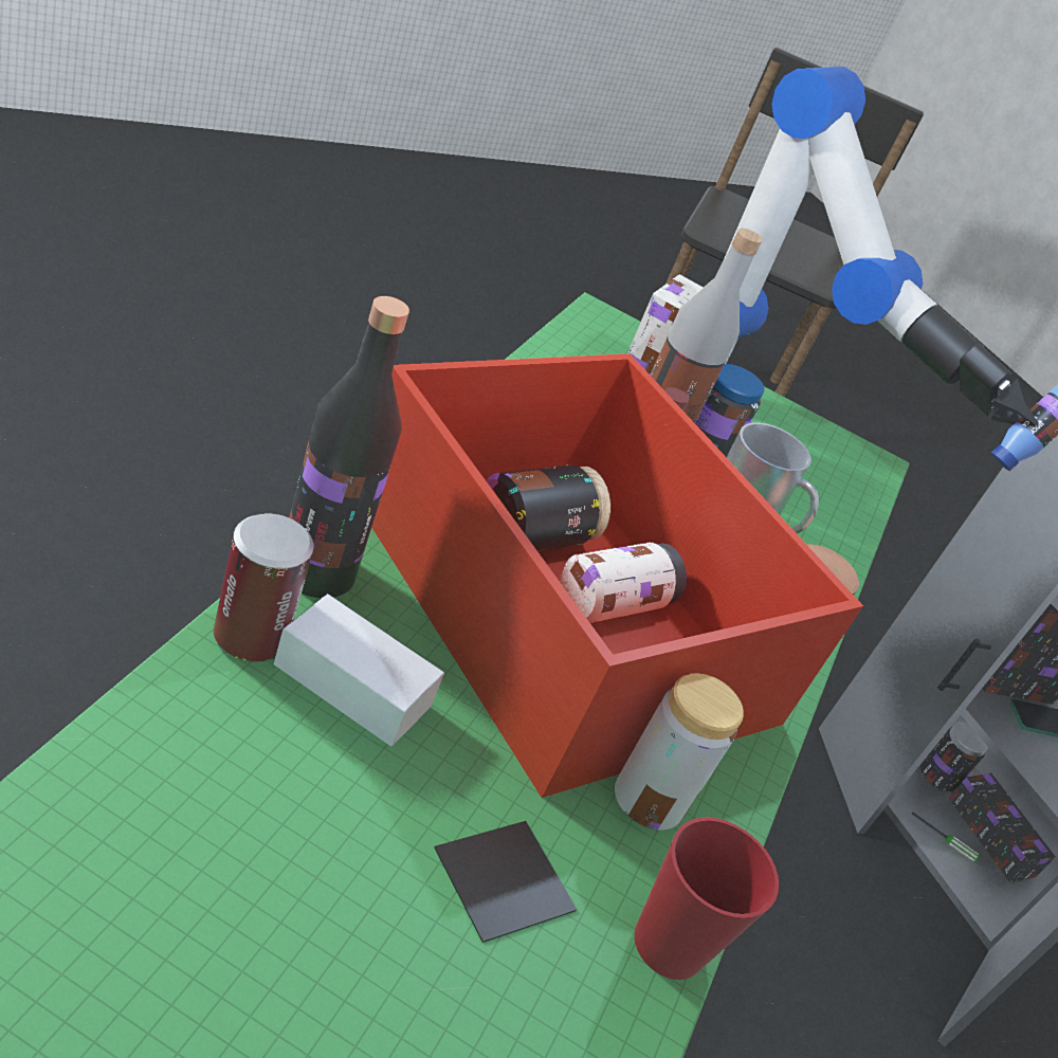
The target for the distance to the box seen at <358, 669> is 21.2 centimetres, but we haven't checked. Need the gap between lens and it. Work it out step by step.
Physical span: about 7.6 cm
Edge pixels: (332, 703), (382, 631)
Span in pixels = sqrt((382 - 332)^2 + (703 - 631)^2) = 88 px
Focal length: about 1210 px
Distance from the camera = focal length * physical span / span in pixels = 1210 * 7.6 / 88 = 104.5 cm
